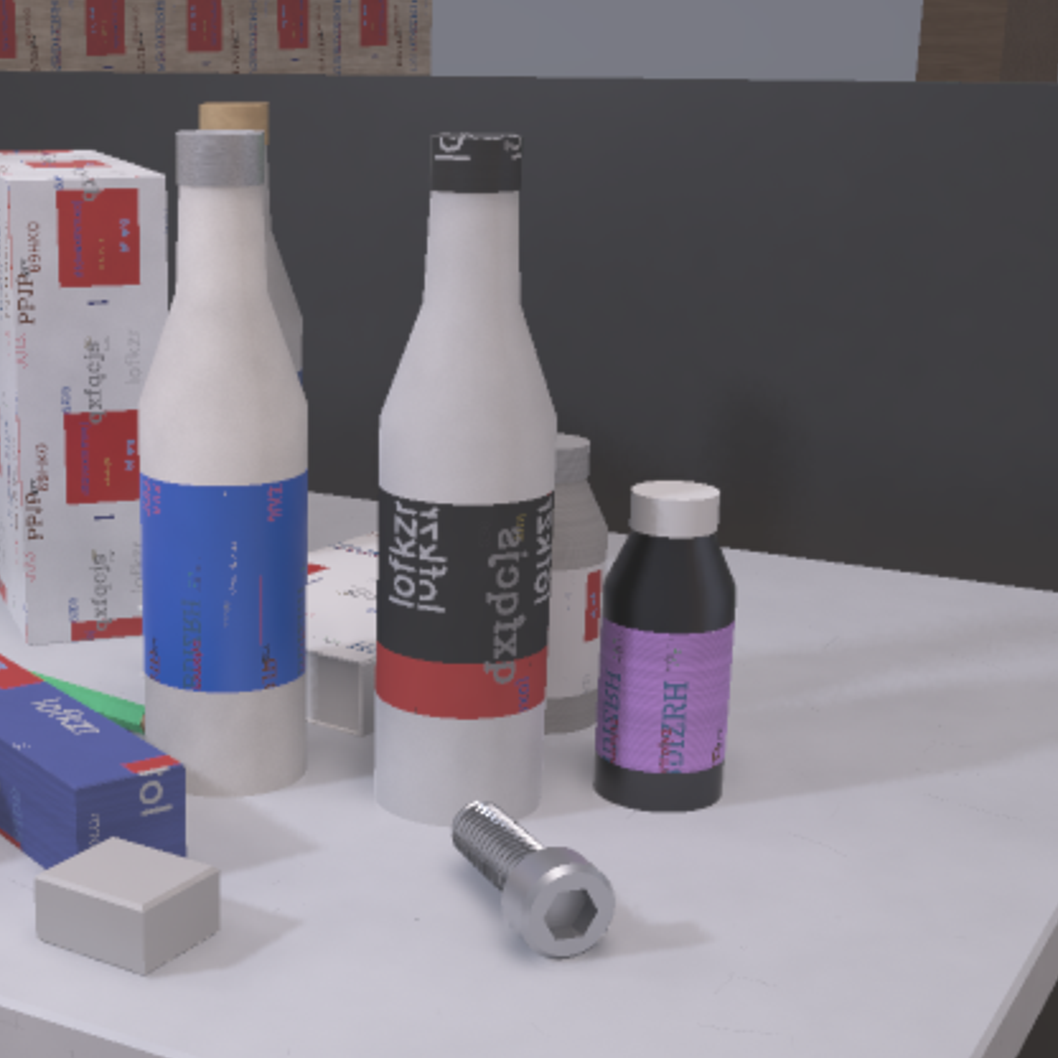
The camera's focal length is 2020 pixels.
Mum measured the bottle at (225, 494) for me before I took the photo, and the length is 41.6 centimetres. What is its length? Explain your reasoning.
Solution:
True size: about 41.6 cm (your figure)
There's nothing to calculate: the length is 41.6 cm.
